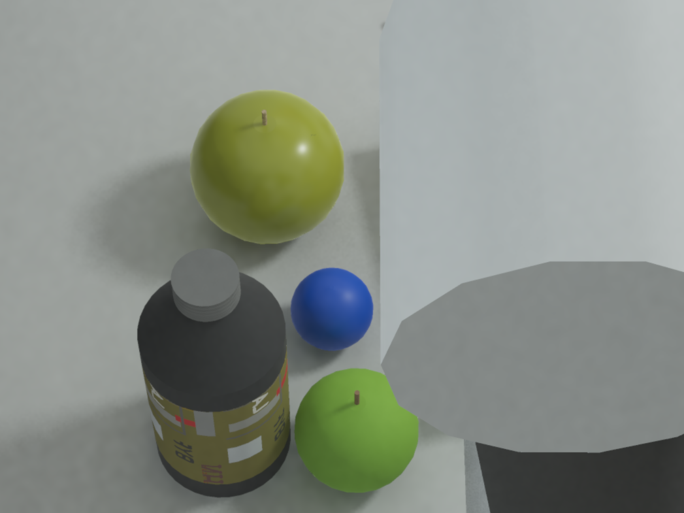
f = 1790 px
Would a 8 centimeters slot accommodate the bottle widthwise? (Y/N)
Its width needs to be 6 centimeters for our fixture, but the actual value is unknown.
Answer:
Y
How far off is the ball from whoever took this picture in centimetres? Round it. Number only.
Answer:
90
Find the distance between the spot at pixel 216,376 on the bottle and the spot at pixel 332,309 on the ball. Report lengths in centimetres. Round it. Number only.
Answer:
12
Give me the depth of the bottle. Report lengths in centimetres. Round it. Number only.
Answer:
80
